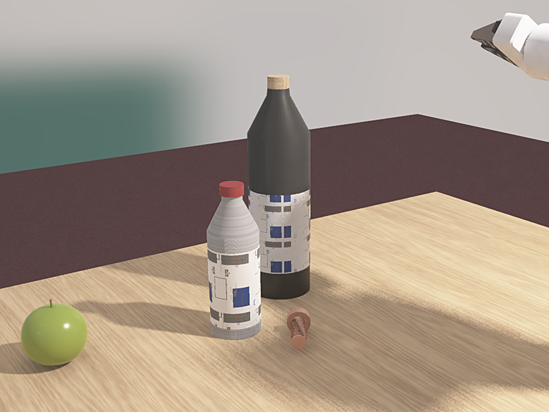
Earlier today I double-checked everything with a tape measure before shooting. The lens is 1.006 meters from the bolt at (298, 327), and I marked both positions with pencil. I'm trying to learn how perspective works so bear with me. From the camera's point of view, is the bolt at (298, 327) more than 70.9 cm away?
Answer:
Yep.
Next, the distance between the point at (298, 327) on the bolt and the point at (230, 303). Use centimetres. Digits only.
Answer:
9.7
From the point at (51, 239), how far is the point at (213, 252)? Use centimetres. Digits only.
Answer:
327.2
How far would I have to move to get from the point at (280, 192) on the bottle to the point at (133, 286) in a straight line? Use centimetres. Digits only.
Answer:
29.6
